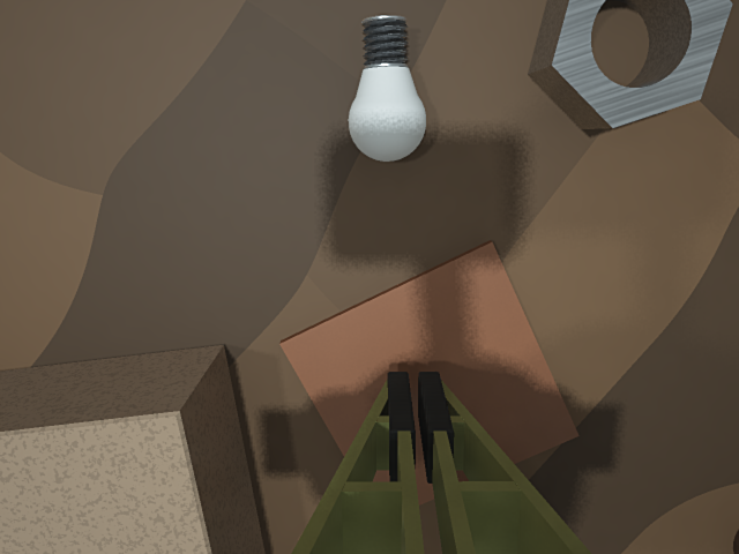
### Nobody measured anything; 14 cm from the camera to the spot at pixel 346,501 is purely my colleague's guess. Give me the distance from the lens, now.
About 10.9 cm.

